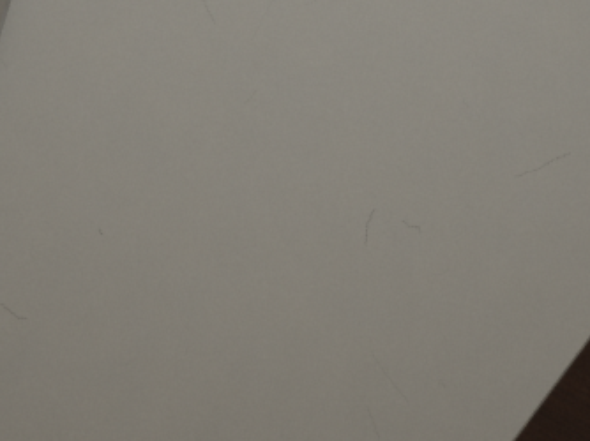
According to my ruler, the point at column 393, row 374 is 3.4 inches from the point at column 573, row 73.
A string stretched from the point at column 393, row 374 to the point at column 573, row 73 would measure 3.4 inches.
